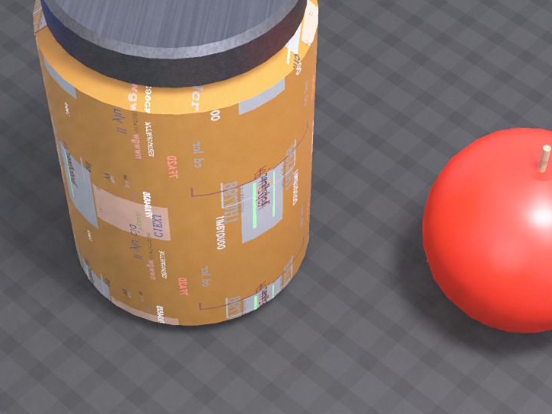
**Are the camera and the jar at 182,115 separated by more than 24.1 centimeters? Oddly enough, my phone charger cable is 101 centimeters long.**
yes

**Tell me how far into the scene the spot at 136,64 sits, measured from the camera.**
35.1 centimeters

